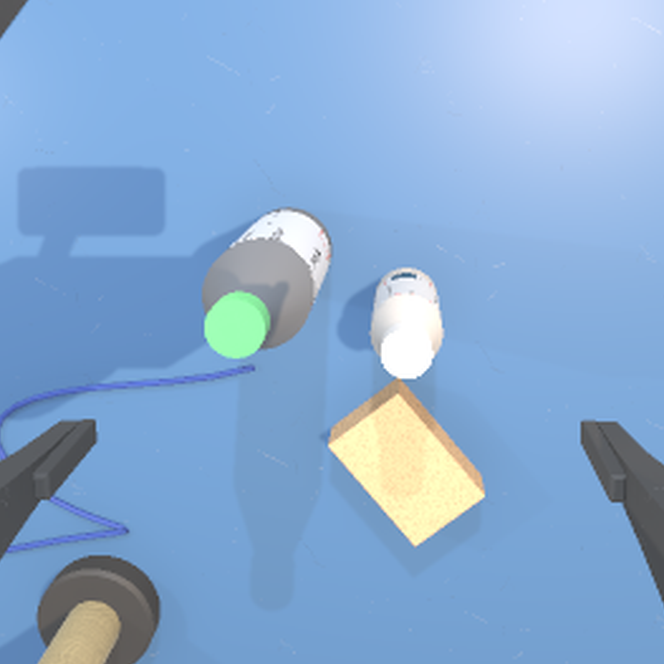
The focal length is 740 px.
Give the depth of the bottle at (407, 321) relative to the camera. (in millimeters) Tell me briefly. Around 445 mm.
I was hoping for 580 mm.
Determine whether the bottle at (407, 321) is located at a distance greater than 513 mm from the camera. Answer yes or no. No
